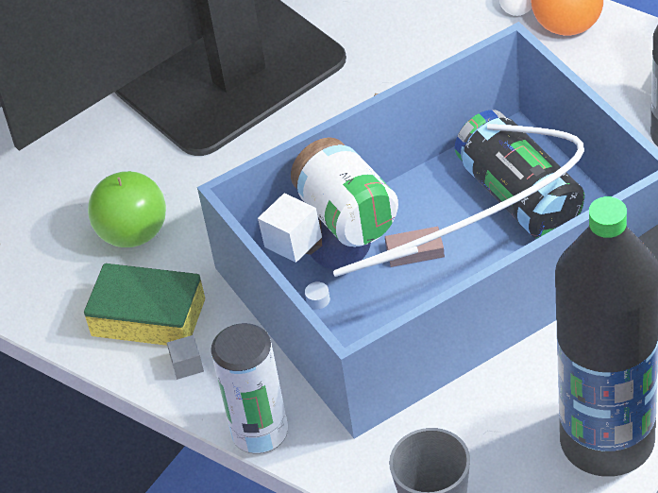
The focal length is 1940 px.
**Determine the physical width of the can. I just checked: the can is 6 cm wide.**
6 cm

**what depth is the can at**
Approximately 199 cm

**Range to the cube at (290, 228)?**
Approximately 211 cm

